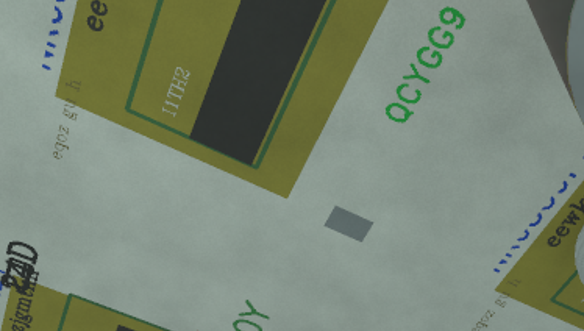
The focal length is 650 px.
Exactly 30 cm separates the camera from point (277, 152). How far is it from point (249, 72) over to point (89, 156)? 8.9 cm.
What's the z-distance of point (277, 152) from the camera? 30 cm.
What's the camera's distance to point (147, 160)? 31.4 cm.
